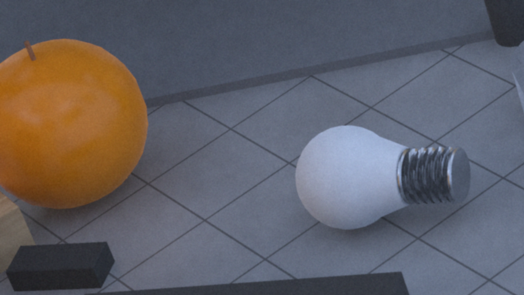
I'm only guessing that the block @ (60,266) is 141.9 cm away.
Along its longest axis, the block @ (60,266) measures 5 cm.
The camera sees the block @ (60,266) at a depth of 113.9 cm.
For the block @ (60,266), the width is 2.2 cm.
